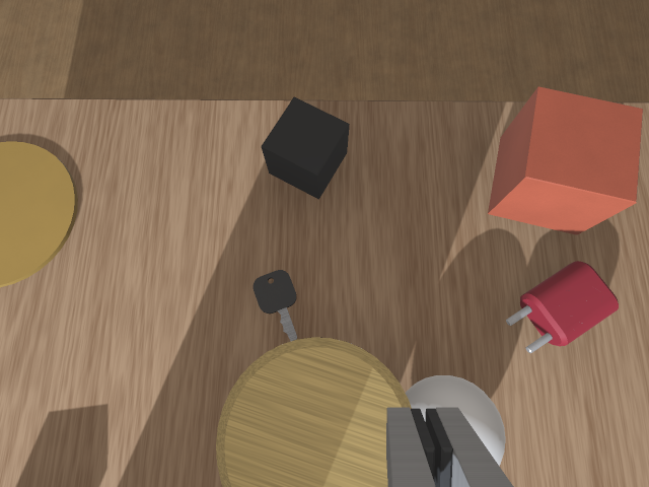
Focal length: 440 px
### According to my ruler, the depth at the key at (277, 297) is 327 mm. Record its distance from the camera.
327 mm

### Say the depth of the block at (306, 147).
~313 mm

